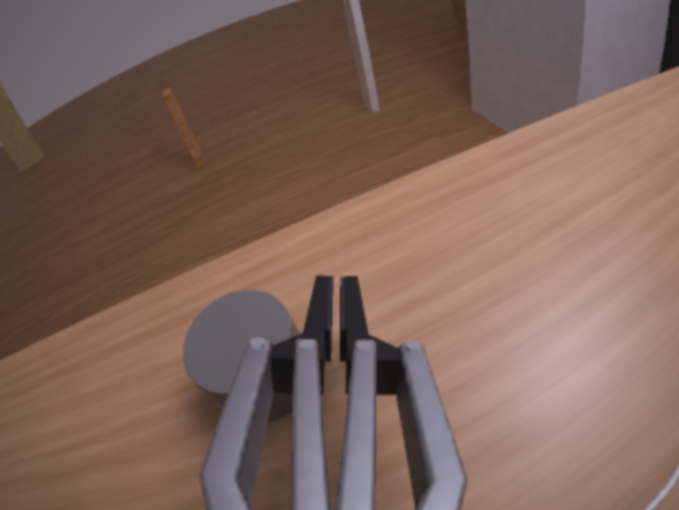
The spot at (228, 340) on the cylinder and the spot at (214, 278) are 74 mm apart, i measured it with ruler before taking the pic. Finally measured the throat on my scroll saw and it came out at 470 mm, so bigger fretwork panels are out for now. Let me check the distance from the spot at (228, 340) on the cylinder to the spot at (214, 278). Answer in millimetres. I get 74 mm.
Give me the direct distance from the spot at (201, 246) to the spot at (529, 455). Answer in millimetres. I get 1101 mm.
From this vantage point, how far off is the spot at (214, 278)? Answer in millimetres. It's 204 mm away.
